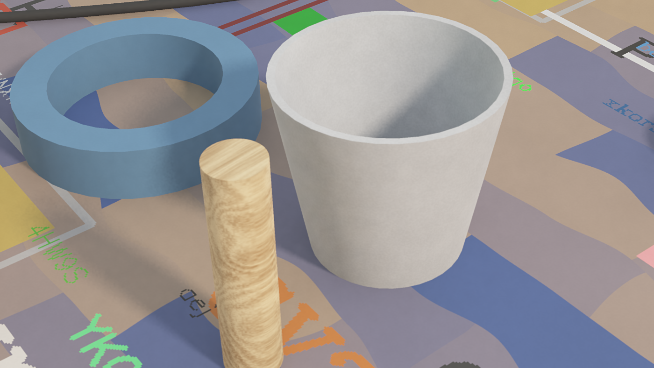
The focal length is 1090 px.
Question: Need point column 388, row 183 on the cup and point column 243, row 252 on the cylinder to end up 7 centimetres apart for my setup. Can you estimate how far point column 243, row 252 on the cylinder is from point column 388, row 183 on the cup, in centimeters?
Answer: 5.7 cm

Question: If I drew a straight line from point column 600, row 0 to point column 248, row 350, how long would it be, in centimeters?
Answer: 30.6 cm

